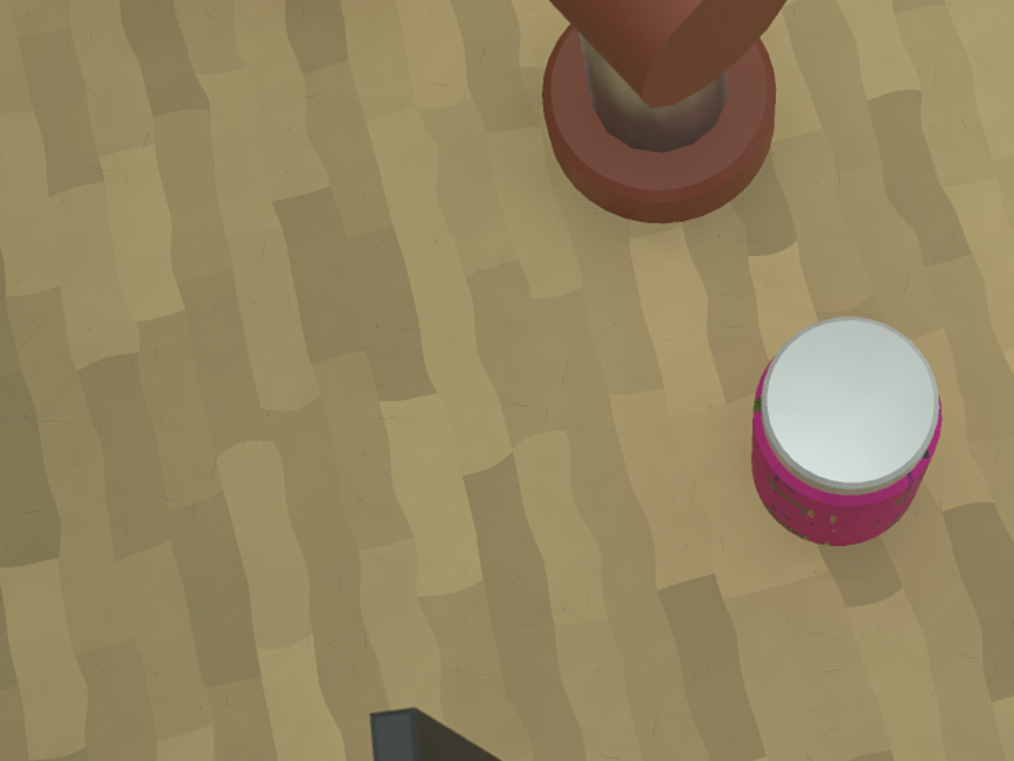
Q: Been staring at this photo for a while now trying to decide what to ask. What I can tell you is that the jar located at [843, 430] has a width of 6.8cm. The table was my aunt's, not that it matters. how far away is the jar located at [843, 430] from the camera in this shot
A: 72cm.
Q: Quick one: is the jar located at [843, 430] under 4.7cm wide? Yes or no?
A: No.
